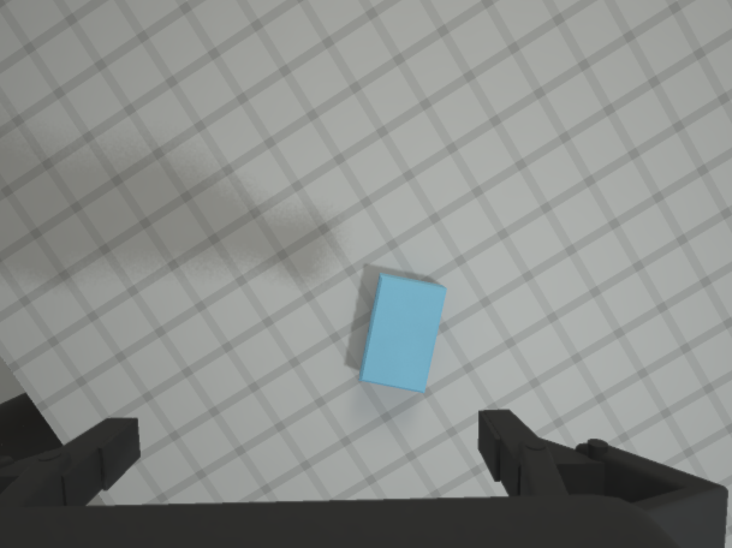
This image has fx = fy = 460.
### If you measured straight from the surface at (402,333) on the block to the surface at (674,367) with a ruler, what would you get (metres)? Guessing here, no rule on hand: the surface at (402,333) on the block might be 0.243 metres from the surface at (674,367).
Approx. 0.166 metres.

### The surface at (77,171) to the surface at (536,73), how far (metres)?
Approx. 0.266 metres.

